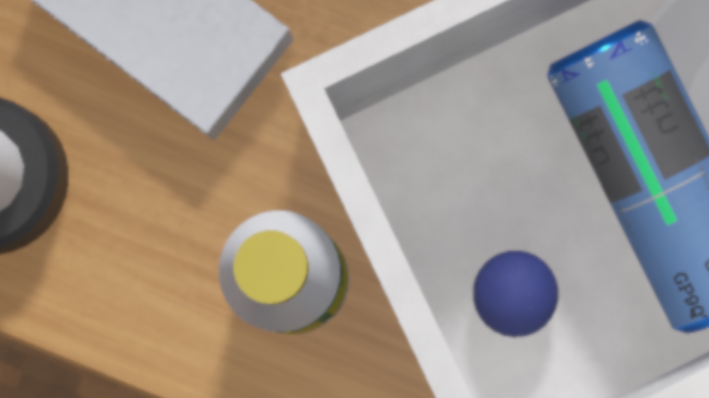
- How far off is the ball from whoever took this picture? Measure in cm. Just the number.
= 91.3
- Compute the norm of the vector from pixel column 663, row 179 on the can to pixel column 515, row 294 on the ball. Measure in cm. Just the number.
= 8.9
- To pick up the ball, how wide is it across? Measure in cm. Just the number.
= 3.8
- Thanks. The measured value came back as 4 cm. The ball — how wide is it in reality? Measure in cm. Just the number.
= 4
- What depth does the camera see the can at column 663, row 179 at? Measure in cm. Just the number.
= 92.4
